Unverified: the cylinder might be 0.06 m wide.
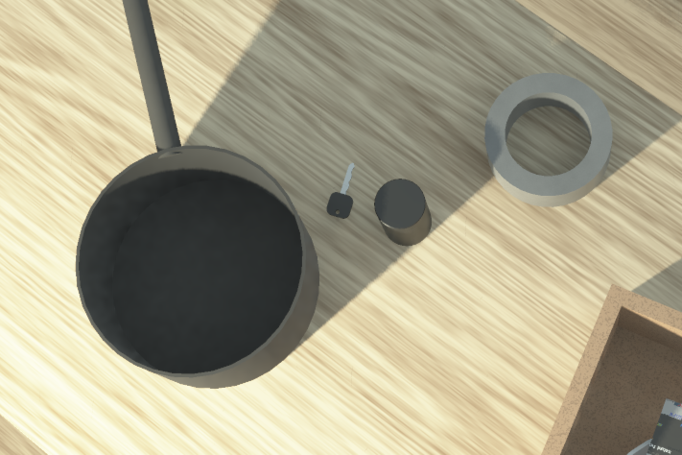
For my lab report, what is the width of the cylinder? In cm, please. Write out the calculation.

Distance ≈ 157.5 cm
Edges: (380, 223), (425, 201)
Size in the image = sqrt((425 - 380)^2 + (223 - 201)^2) = 50 px
Focal length ≈ 1830 px
True size = distance * size in the image / focal length = 157.5 * 50 / 1830 = 4.3 cm
